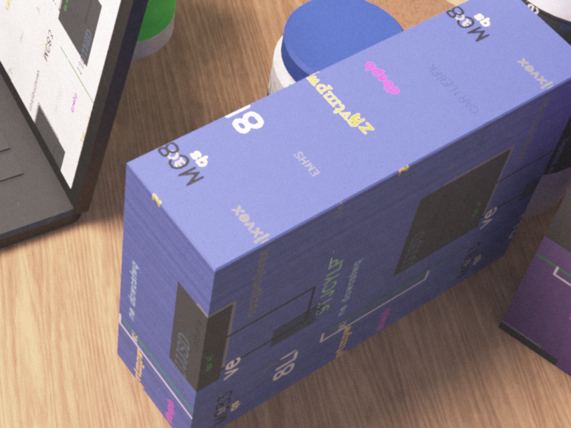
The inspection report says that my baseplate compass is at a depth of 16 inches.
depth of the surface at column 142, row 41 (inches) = 29.5
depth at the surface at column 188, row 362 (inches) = 21.9
